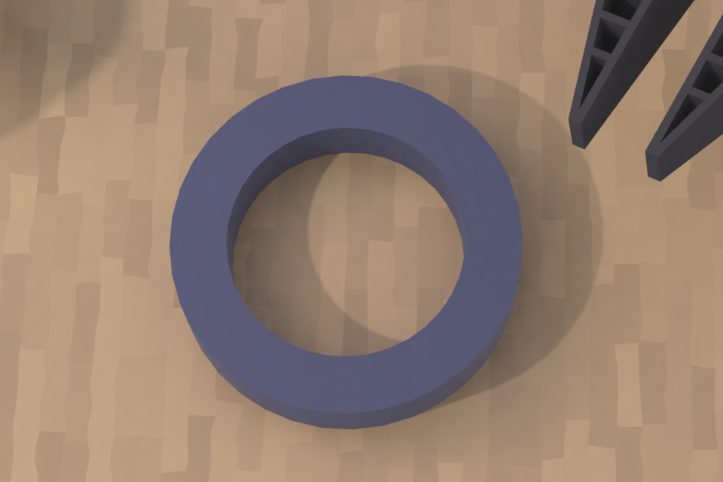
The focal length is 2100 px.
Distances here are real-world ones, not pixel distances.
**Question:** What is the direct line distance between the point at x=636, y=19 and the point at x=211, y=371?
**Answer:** ~194 mm.

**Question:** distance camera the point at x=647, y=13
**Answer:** ~576 mm.

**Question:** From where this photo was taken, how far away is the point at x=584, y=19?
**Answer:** ~714 mm.

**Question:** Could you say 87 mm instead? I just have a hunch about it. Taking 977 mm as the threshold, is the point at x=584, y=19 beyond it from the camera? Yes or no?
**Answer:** No.

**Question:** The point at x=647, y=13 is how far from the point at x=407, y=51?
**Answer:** ~151 mm.

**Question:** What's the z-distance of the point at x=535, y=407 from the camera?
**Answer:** ~675 mm.

